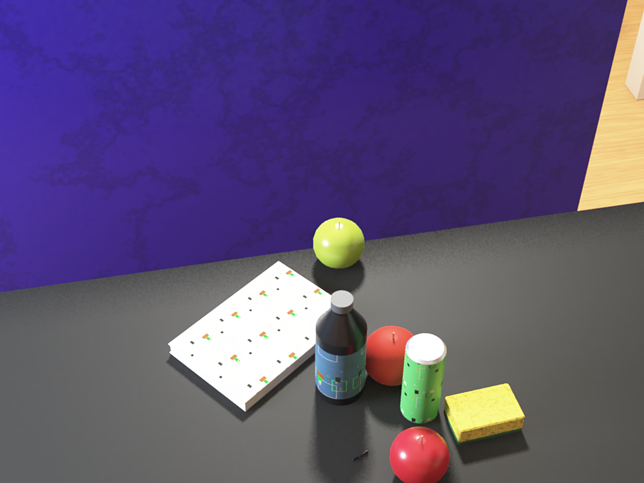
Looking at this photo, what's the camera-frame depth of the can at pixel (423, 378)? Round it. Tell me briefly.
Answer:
The can at pixel (423, 378) sits 1.3 meters from the camera.
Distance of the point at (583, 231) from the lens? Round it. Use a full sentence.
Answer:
Measured from the camera, the point at (583, 231) is 1.7 meters away.
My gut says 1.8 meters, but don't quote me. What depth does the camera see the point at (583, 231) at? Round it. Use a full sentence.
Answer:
The point at (583, 231) has a depth from the camera of 1.7 meters.
